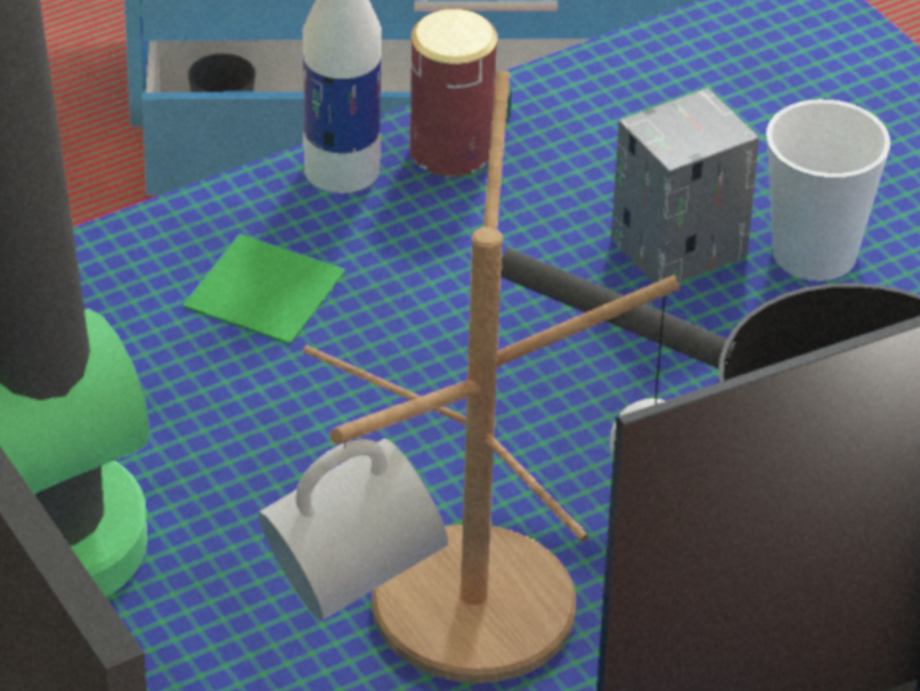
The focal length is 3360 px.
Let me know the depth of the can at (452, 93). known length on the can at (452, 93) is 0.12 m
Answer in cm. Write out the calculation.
Physical size = 12.0 cm, as given
Edges: (450, 176), (455, 10)
Size in the image = √((455 - 450)² + (176 - 10)²) = 166 px
Depth = focal length · physical size / size in the image = 3360 · 12.0 / 166 = 242.9 cm
